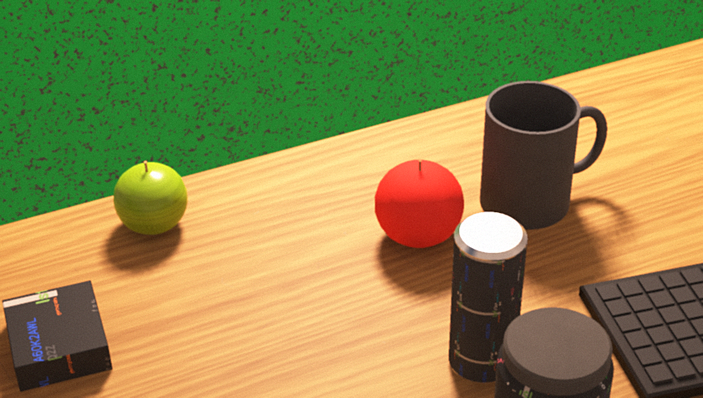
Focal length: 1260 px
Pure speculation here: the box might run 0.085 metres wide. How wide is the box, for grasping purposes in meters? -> About 0.072 metres
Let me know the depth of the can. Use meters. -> About 0.916 metres
